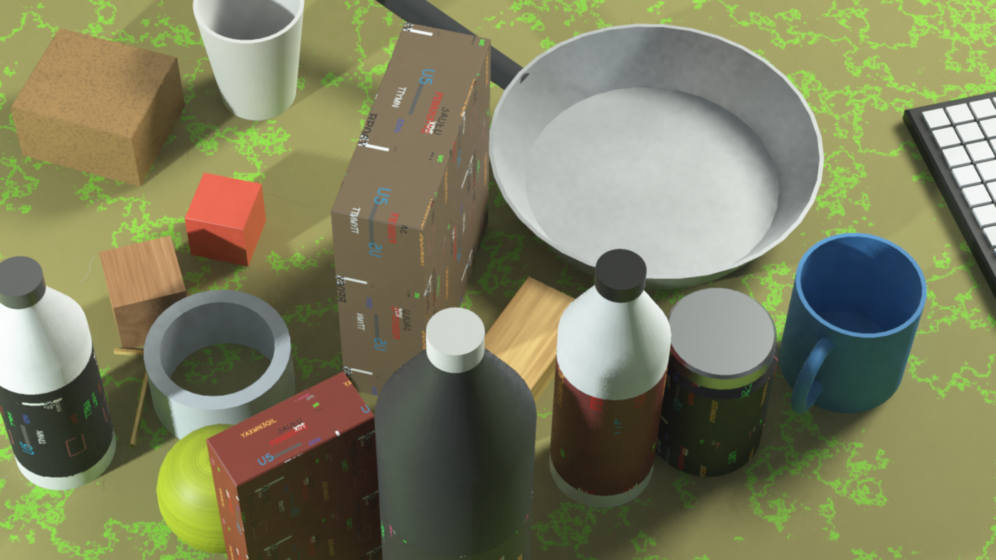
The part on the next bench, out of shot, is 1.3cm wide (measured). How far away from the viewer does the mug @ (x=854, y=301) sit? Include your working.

Real span ~ 8.3 cm
Edge pixels: (787, 314), (913, 341)
Span in pixels = sqrt((913 - 787)**2 + (341 - 314)**2) = 129 px
Focal length ~ 2080 px
Depth = focal length * real span / span in pixels = 2080 * 8.3 / 129 = 133.8 cm
